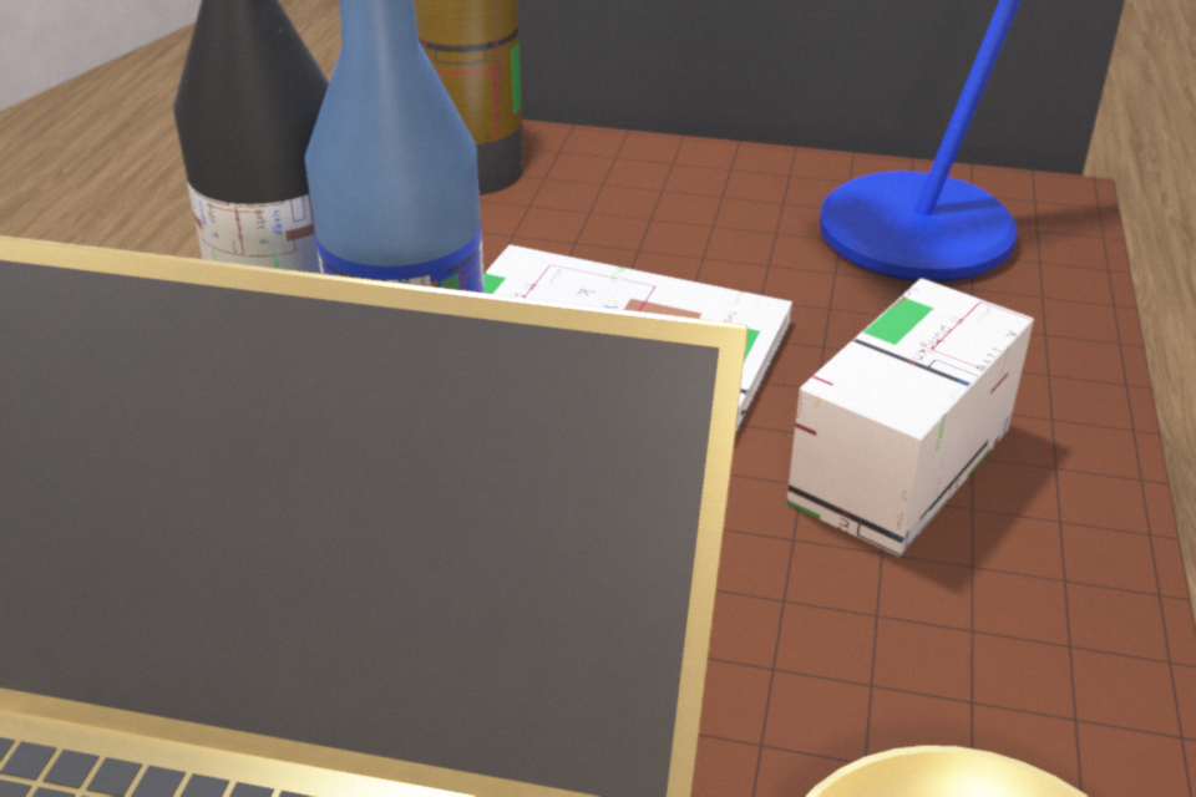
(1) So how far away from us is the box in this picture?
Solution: Around 24.8 inches.
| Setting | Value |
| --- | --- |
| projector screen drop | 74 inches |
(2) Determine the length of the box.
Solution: 5.8 inches end to end.
